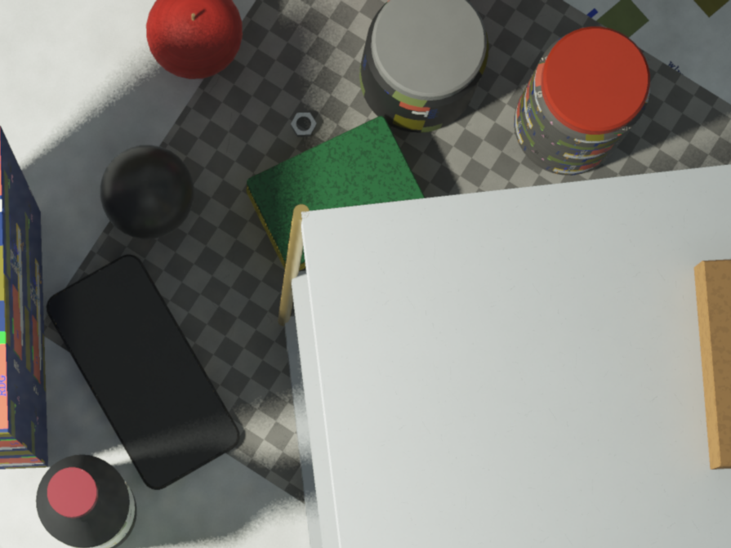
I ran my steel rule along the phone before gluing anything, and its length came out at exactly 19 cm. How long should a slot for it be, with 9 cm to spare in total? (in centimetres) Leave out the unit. 28
